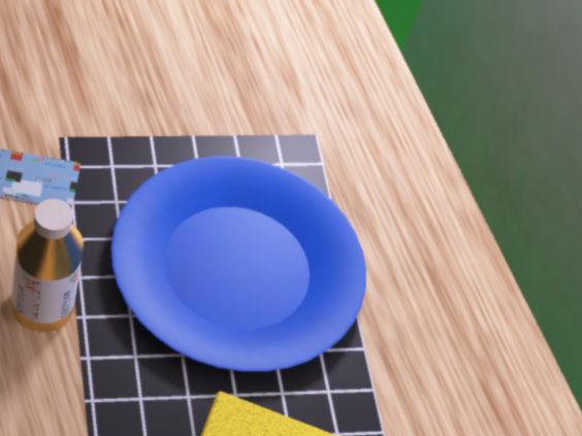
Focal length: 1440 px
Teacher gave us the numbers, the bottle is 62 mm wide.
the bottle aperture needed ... 62 mm.
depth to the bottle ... 1356 mm.
